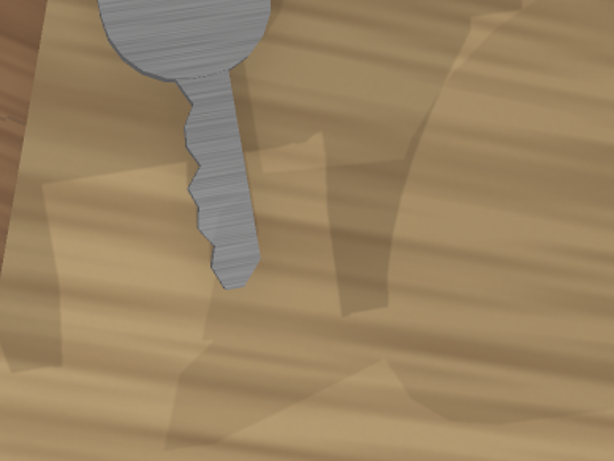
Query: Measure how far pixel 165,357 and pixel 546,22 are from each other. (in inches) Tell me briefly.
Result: Straight-line distance, pixel 165,357 to pixel 546,22: 2.5 inches.
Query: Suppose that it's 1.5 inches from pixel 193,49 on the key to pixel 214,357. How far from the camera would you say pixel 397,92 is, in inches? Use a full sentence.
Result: Seen from the camera, pixel 397,92 lies at a depth of 5.2 inches.
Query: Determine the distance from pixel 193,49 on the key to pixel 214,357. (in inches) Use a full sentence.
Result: Measured point to point, pixel 193,49 on the key and pixel 214,357 are 1.5 inches apart.
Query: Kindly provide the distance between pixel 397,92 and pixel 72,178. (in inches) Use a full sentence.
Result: The distance from pixel 397,92 to pixel 72,178 is 1.7 inches.
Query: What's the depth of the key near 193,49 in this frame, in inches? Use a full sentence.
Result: The key near 193,49 has a depth from the camera of 4.9 inches.
